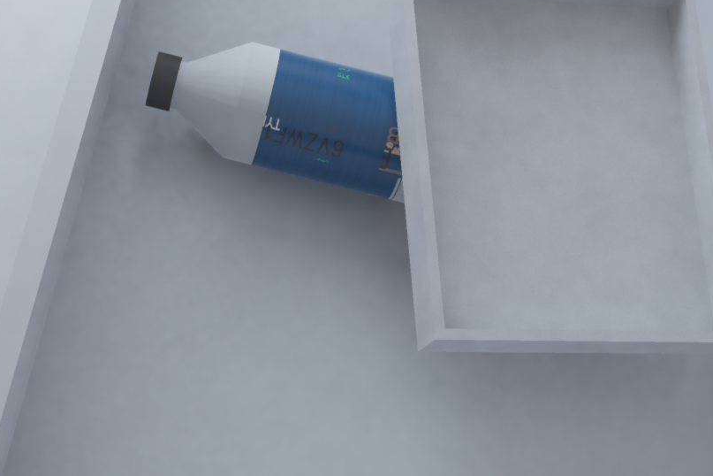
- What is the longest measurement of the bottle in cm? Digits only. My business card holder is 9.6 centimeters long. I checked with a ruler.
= 13.4
